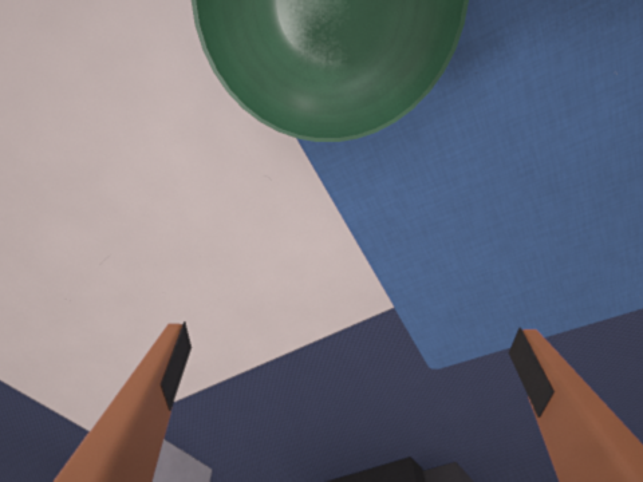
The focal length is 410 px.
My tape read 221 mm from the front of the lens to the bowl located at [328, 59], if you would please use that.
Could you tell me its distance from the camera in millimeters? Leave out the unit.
221
